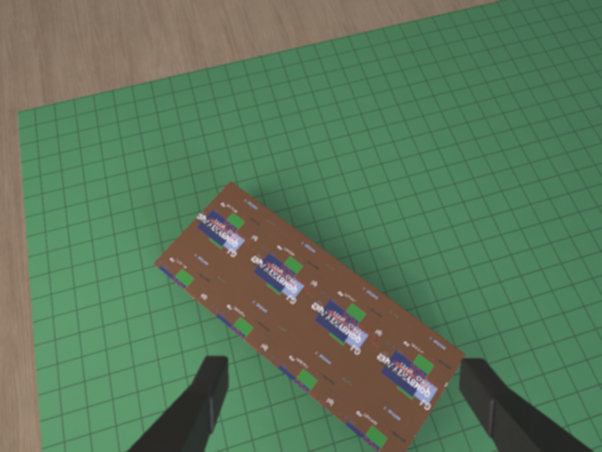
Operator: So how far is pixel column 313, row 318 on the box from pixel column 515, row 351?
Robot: About 18.7 cm
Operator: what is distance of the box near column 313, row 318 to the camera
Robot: About 35.2 cm
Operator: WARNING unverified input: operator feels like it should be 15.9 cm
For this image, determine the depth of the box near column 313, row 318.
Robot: About 35.2 cm
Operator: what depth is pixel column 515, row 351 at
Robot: About 38.2 cm
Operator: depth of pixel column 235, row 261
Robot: About 36.9 cm
